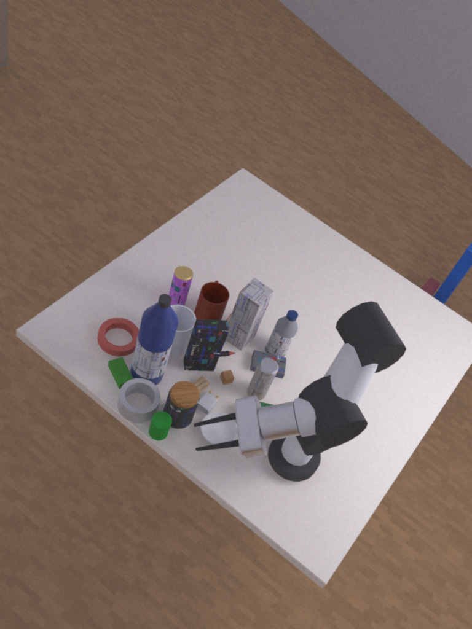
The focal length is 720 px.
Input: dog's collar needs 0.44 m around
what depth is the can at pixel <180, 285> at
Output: 1.98 m.
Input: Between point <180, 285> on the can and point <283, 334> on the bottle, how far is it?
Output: 0.31 m.
